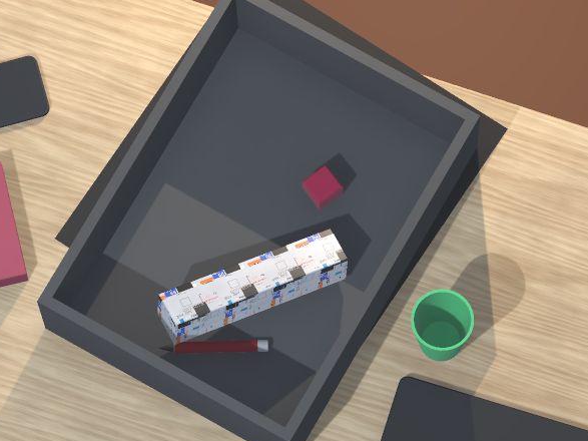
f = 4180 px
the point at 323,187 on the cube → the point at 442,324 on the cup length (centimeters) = 19
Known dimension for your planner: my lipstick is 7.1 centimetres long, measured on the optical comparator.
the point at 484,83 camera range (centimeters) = 513
